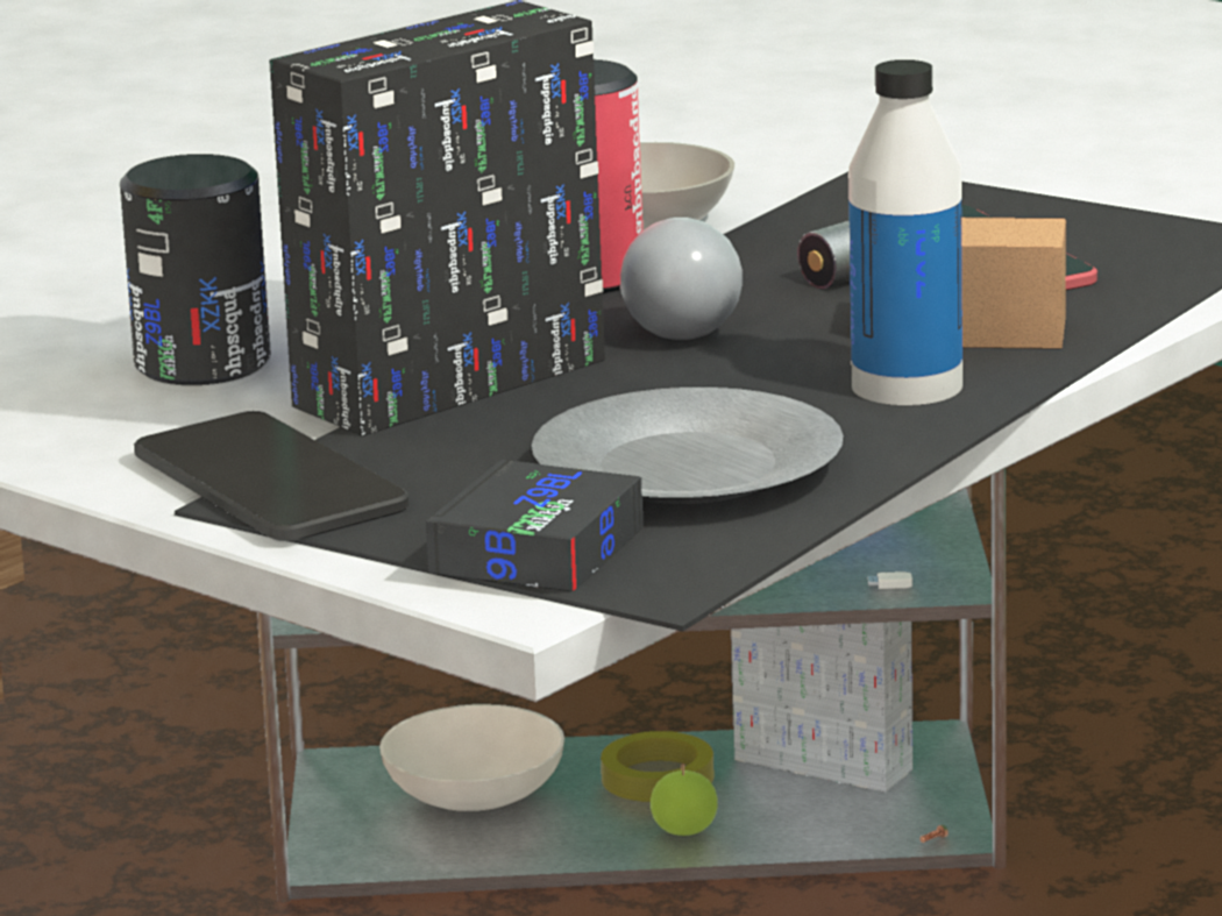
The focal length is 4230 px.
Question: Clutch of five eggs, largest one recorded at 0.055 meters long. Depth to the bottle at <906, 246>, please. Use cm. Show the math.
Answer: True span ≈ 18.1 cm
Edge pixels: (903, 59), (907, 404)
Span in pixels = √((907 − 903)² + (404 − 59)²) = 345 px
Depth = focal length × true span ÷ span in pixels = 4230 × 18.1 ÷ 345 = 221.9 cm
